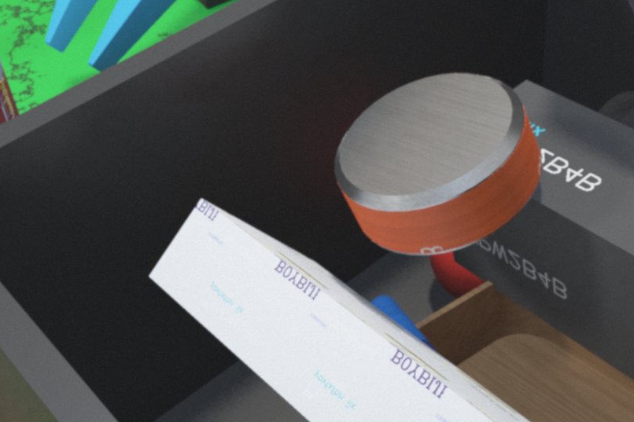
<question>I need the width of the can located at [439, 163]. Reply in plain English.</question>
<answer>About 82 mm across.</answer>
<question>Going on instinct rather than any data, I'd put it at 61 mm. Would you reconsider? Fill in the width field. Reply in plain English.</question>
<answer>Something like 82 mm.</answer>
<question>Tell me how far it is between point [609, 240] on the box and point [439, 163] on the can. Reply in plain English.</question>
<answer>75 mm or so.</answer>
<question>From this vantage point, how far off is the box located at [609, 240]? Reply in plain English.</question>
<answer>It's 415 mm away.</answer>
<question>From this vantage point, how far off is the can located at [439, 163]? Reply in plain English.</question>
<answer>It's roughly 416 mm from the lens.</answer>
